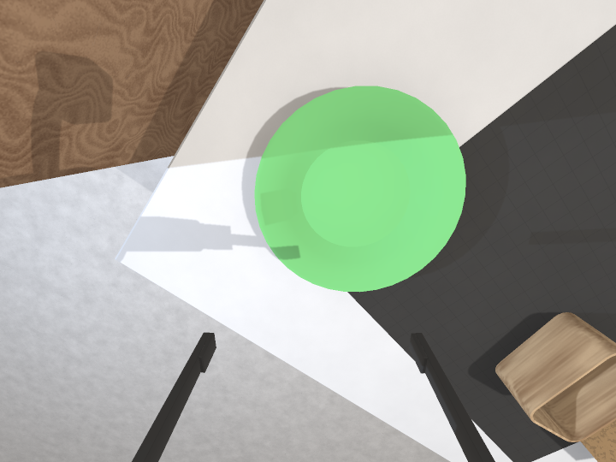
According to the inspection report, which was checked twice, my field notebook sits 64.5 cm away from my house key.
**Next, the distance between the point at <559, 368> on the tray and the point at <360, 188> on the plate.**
About 23.2 cm.

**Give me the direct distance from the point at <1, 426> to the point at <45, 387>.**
About 50.1 cm.

